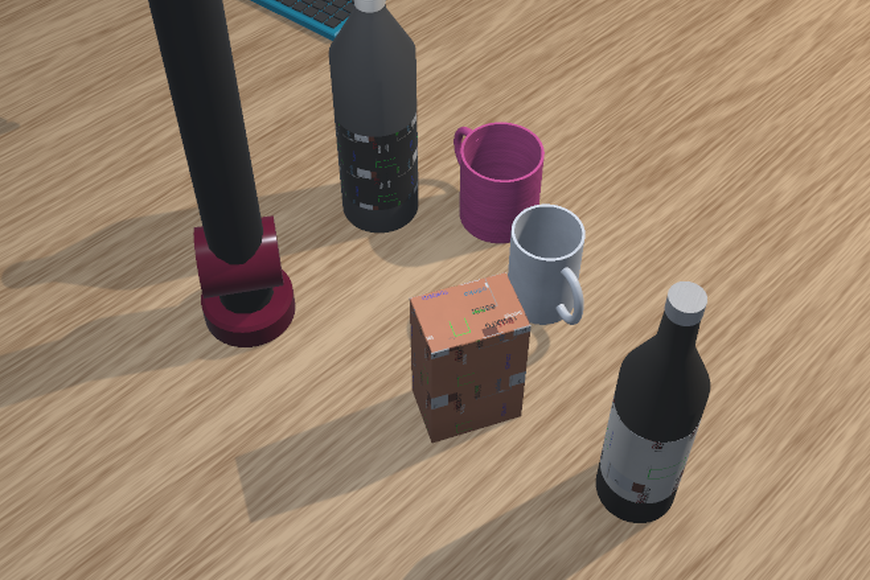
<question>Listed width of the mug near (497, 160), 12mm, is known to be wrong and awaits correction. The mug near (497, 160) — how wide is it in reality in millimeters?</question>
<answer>That'd be about 88mm.</answer>
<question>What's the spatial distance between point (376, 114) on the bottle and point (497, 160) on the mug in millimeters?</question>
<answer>About 208mm, straight-line.</answer>
